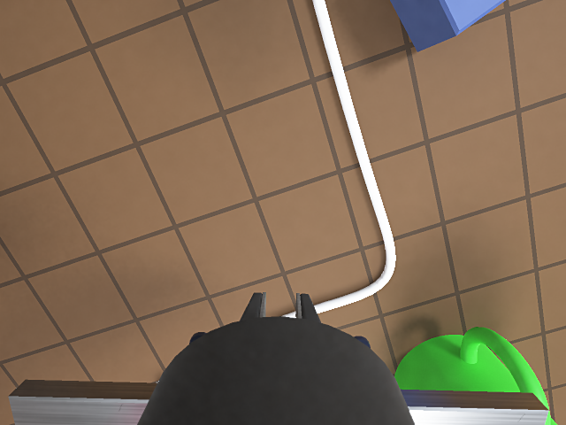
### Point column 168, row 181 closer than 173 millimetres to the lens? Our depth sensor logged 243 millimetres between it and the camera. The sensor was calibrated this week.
no

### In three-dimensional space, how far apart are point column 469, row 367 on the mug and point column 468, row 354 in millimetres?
9

